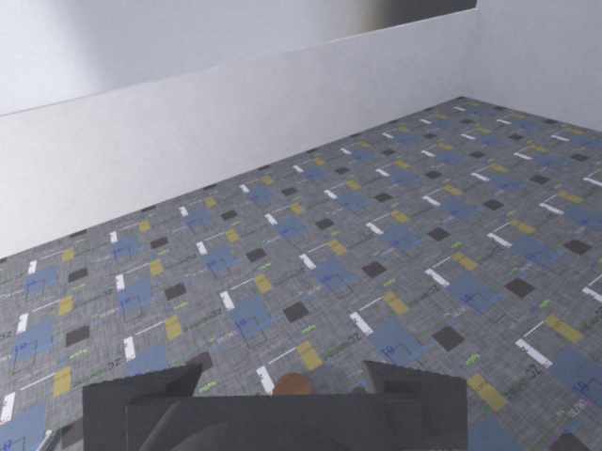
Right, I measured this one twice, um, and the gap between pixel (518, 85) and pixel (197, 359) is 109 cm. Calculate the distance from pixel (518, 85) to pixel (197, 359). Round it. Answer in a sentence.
A string stretched from pixel (518, 85) to pixel (197, 359) would measure 109 cm.
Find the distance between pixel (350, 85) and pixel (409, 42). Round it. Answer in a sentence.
The Euclidean distance from pixel (350, 85) to pixel (409, 42) measures 21 cm.
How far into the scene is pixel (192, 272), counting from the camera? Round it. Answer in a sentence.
Pixel (192, 272) has a depth from the camera of 55 cm.
